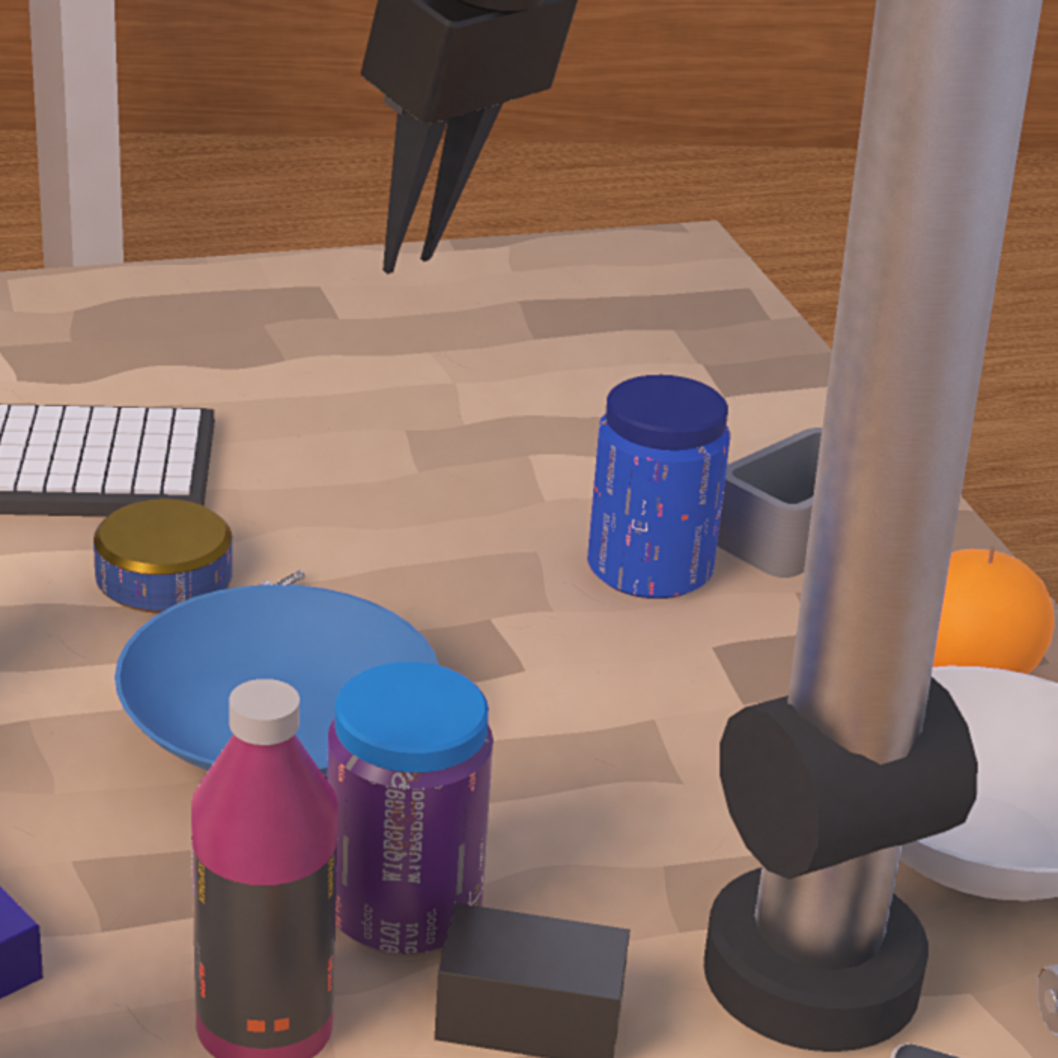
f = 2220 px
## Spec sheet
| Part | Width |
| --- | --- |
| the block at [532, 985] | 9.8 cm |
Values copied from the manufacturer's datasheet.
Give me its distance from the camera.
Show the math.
Actual size = 9.8 cm (your figure)
Opposite edges: (438, 971), (621, 999)
Apparent size = sqrt((621 - 438)**2 + (999 - 971)**2) = 185 px
Depth = focal length * actual size / apparent size = 2220 * 9.8 / 185 = 117.6 cm
